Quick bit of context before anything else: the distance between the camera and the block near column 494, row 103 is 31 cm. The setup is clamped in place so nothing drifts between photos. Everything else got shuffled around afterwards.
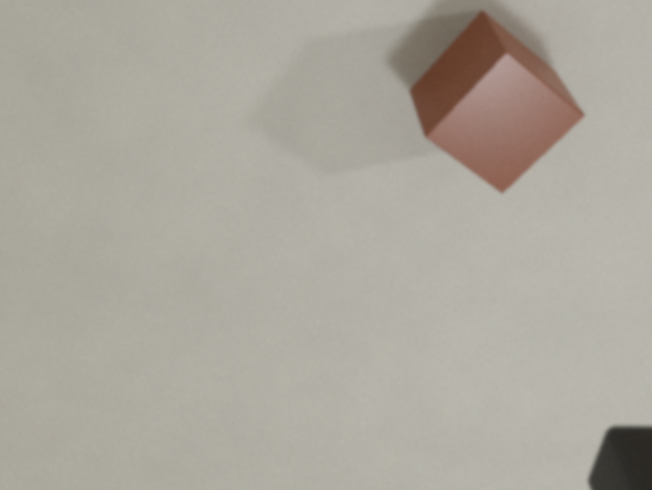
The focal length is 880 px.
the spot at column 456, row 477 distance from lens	47.9 cm
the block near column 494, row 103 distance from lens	31 cm
